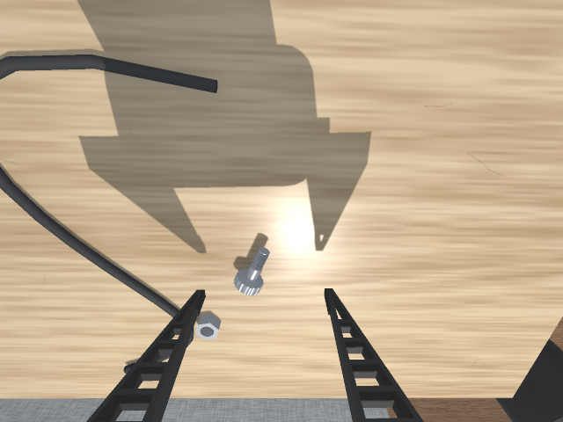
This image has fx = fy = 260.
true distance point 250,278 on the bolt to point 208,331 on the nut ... 69 mm
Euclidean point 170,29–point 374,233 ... 161 mm
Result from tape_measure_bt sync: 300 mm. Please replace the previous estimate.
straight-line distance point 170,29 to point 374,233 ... 300 mm
